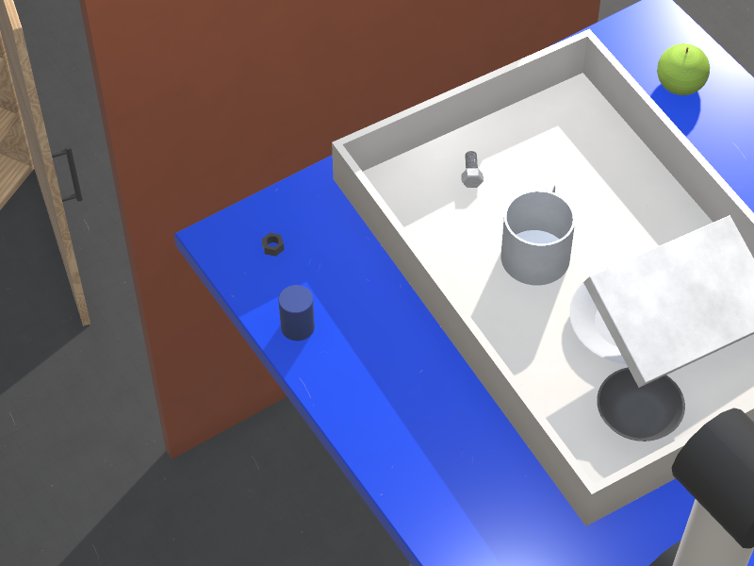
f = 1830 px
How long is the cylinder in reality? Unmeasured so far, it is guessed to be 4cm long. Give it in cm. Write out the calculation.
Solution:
Distance from the camera ≈ 224.8 cm
Endpoints: (294, 285), (299, 339)
Size in the image = √((299 - 294)² + (339 - 285)²) = 54 px
Physical size = distance from the camera · size in the image / focal length = 224.8 · 54 / 1830 = 6.6 cm
